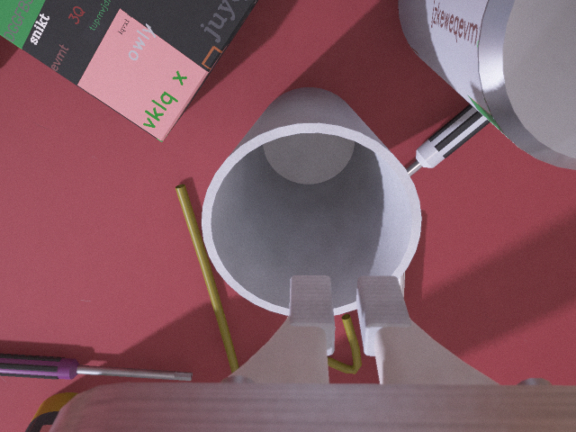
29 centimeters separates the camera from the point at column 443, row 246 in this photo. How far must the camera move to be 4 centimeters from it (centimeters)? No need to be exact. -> 25 centimeters.
